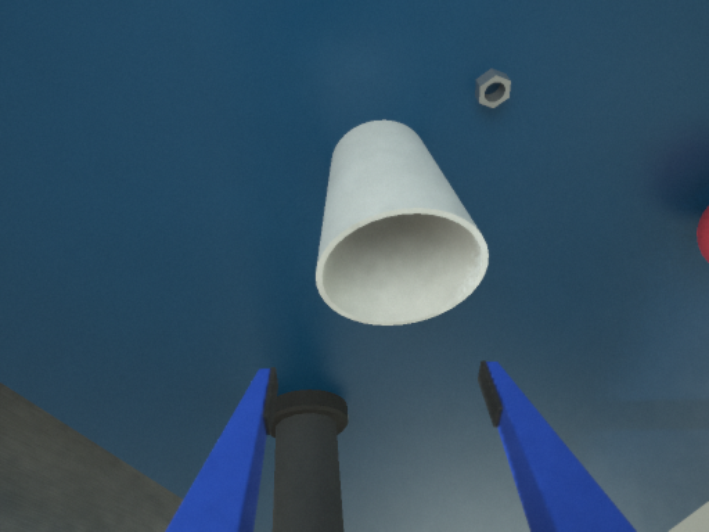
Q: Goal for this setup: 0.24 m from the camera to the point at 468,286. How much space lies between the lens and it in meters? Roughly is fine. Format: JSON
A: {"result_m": 0.23}
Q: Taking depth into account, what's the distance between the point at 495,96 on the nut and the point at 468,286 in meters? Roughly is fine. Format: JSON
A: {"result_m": 0.1}
